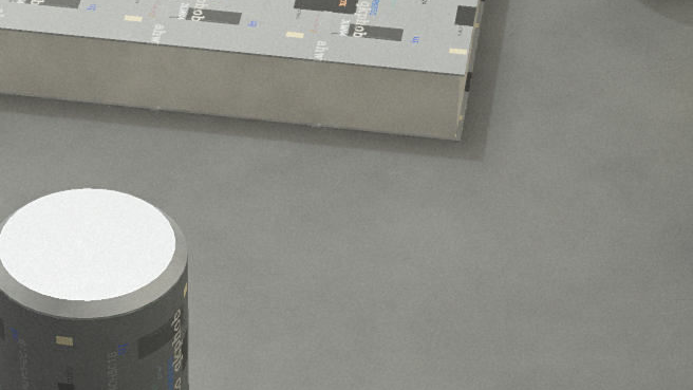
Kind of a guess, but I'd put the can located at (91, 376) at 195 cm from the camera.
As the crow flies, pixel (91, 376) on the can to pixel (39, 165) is 25 cm.
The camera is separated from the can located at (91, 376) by 100 cm.
